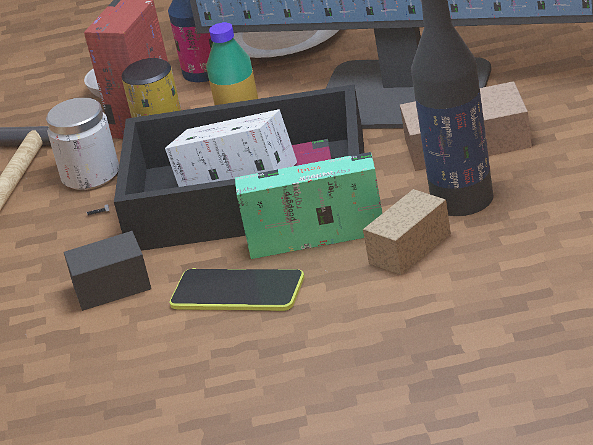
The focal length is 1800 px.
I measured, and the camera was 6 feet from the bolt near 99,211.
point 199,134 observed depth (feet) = 6
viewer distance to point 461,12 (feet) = 6
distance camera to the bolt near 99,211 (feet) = 6
